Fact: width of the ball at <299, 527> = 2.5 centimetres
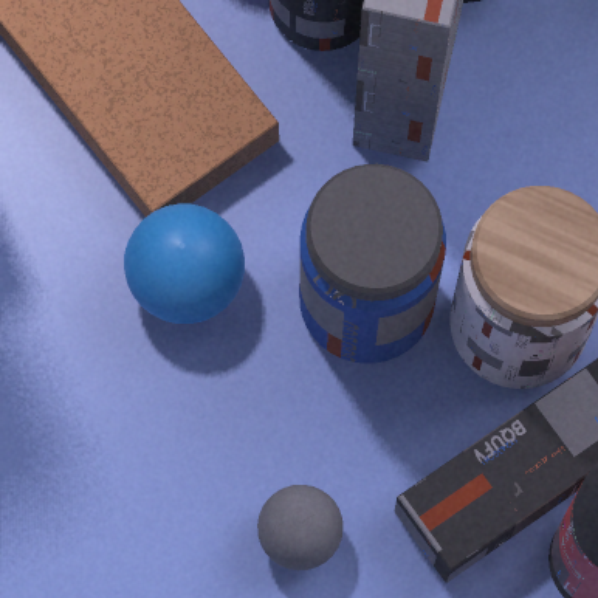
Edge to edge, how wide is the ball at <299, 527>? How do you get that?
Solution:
Physical span = 2.5 cm (given)
So the width is 2.5 cm.
